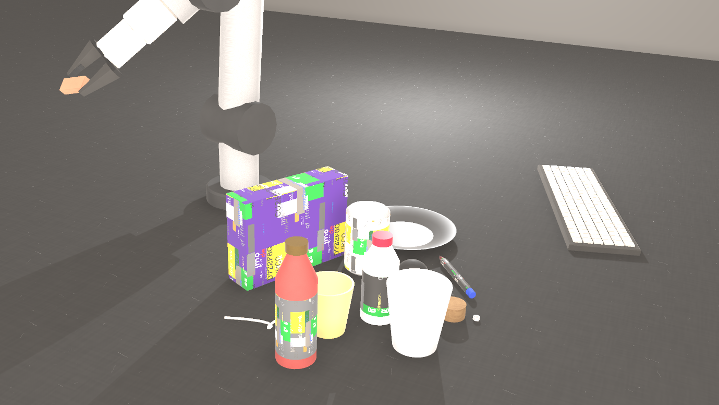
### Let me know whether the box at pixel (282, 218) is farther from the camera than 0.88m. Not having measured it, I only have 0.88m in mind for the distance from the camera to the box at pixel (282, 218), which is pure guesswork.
yep

